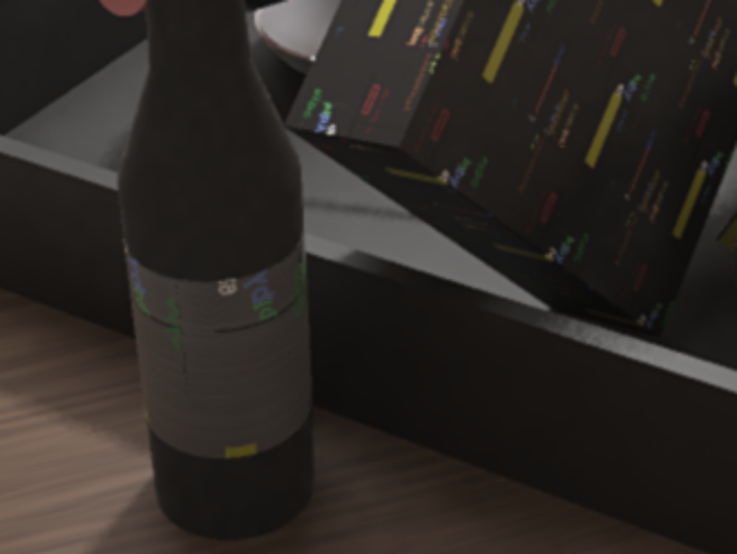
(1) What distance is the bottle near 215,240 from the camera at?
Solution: Maybe 488 millimetres.
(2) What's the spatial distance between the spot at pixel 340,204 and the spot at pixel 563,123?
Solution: Around 195 millimetres, point to point.
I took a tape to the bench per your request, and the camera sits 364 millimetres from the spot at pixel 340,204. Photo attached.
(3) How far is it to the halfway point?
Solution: That would be 182 millimetres.
